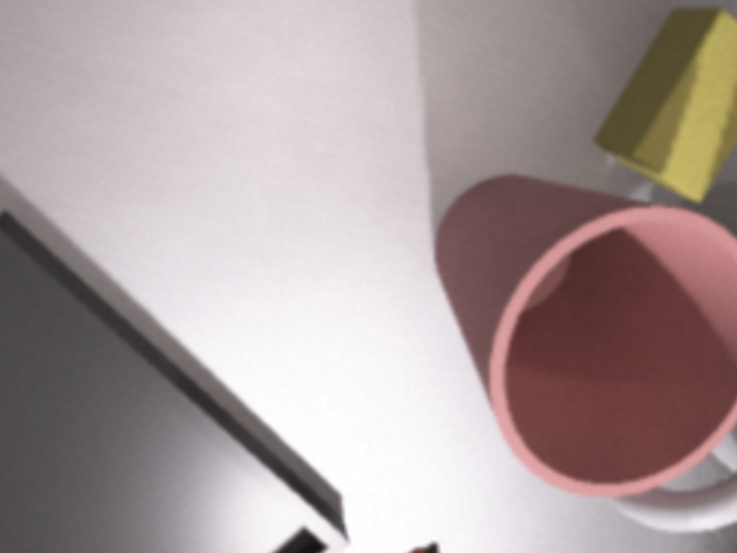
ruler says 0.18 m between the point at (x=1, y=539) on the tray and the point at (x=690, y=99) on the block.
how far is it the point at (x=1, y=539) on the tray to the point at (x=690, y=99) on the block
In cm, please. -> 18 centimetres.
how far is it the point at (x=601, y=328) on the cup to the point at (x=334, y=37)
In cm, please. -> 8.8 centimetres.
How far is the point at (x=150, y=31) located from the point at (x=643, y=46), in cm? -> 11.2 centimetres.
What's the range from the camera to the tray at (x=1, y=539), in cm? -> 19.8 centimetres.
